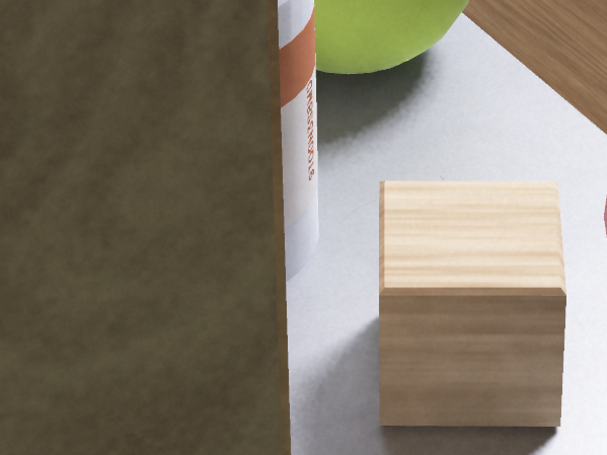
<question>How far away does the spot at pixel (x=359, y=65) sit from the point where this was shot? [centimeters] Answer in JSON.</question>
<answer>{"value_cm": 66.8}</answer>
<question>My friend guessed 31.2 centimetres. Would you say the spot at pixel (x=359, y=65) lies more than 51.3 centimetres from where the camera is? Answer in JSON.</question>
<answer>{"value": true}</answer>
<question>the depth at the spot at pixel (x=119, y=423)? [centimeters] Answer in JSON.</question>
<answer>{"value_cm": 43.7}</answer>
